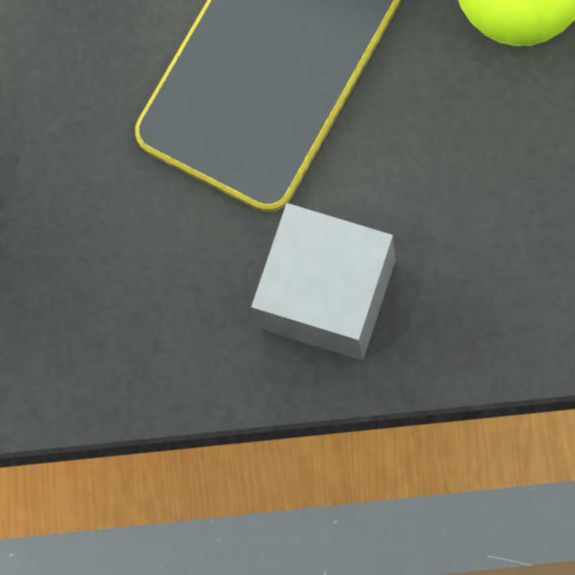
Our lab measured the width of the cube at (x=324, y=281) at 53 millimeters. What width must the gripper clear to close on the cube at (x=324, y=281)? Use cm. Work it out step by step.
Actual size ≈ 5.3 cm (from the question)
No estimate is needed, so the answer is 5.3 cm.
